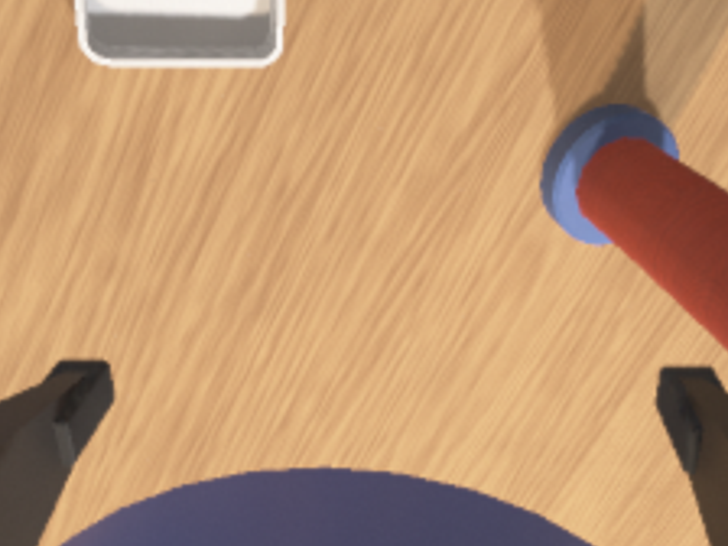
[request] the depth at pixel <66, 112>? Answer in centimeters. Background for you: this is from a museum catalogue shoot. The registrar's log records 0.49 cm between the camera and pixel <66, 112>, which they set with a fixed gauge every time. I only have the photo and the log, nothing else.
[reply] I think there's been a mix-up: it looks like 36.2 cm, not 0.49 cm.
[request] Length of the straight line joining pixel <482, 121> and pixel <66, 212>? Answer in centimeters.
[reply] about 22.9 cm
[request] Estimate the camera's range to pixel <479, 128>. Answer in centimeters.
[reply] about 42.2 cm
